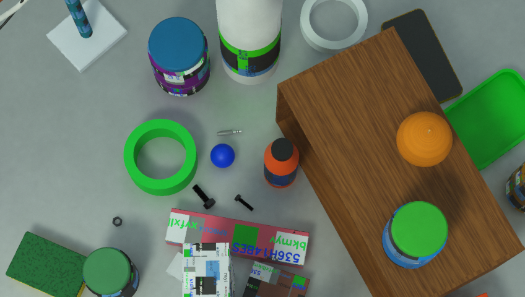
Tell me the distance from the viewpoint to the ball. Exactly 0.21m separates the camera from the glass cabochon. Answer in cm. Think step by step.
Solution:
Real size ≈ 3.5 cm
Opposite edges: (210, 155), (234, 155)
Size in the image = 234 - 210 = 24 px
Focal length ≈ 1080 px
Depth = focal length · real size / size in the image = 1080 · 3.5 / 24 = 157.5 cm
